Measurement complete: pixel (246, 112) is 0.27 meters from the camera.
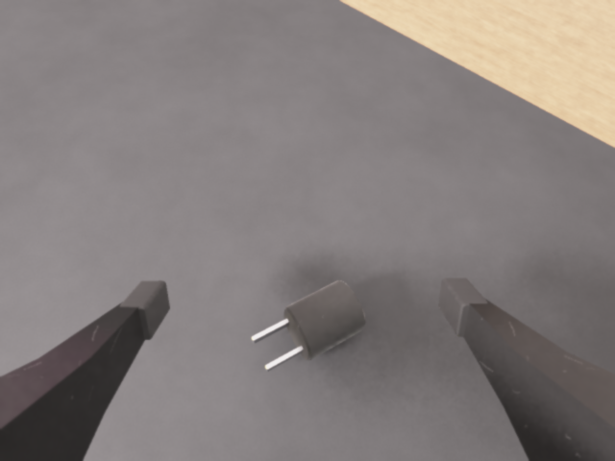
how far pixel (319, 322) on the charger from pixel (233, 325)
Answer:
Approximately 0.053 meters.
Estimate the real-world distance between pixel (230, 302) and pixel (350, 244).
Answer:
Approximately 0.078 meters.
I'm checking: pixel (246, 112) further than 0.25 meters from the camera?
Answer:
Yes.
